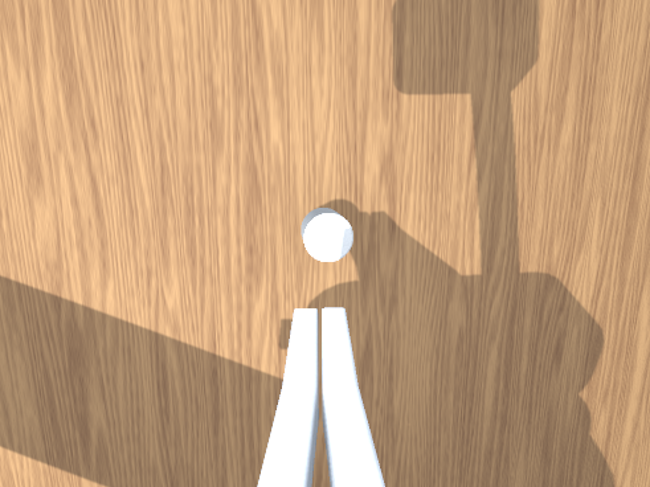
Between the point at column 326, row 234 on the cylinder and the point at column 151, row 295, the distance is 108 mm.
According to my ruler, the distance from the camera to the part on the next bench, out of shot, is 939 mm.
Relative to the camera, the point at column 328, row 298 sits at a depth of 235 mm.
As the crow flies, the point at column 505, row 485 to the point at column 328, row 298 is 193 mm.
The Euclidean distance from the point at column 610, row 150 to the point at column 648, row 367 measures 157 mm.
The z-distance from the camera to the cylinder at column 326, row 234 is 198 mm.
